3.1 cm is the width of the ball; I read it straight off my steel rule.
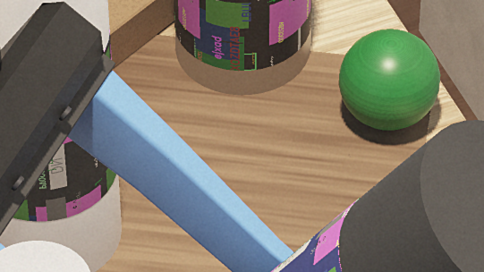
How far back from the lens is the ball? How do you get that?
Physical size ≈ 3.1 cm, as given
Endpoints: (339, 79), (439, 79)
Size in pixels = 439 - 339 = 100 px
Focal length ≈ 2600 px
Distance from the camera = focal length · physical size / size in pixels = 2600 · 3.1 / 100 = 80.6 cm
